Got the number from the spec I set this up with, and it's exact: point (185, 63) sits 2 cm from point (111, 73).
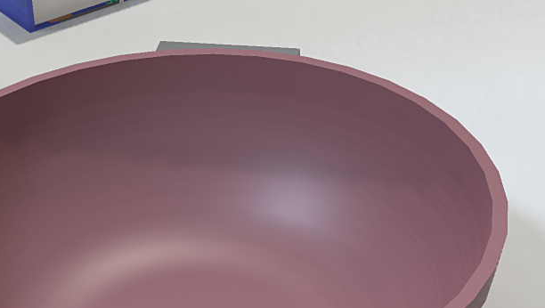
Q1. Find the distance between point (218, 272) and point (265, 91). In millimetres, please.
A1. ~51 millimeters

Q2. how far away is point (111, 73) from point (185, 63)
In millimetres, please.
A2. 20 millimeters

